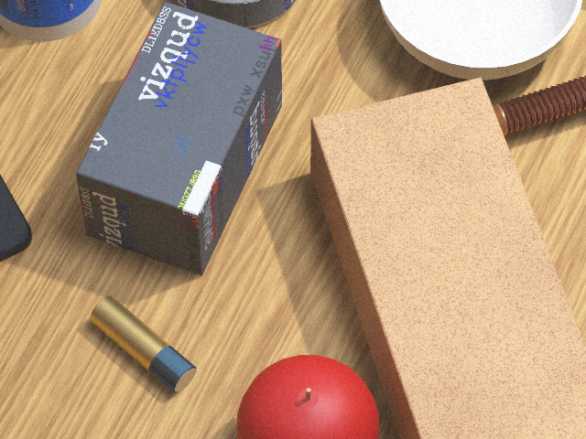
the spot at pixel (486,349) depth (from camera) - 1149 mm
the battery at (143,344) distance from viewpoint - 1198 mm
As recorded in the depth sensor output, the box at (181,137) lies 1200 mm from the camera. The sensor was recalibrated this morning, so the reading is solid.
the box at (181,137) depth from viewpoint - 1200 mm
